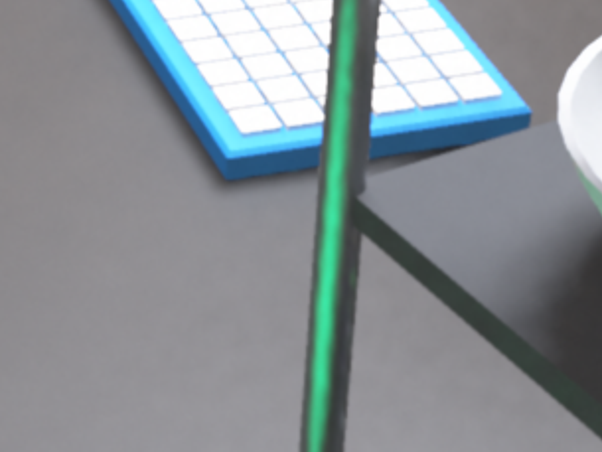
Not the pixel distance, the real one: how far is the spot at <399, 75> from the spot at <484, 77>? 3 cm.
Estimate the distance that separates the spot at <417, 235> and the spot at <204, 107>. 37 cm.
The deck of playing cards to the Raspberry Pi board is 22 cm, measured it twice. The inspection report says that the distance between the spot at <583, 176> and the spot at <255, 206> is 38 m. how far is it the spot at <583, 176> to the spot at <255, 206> About 38 cm, going by the photo. Is 38 m a typo?
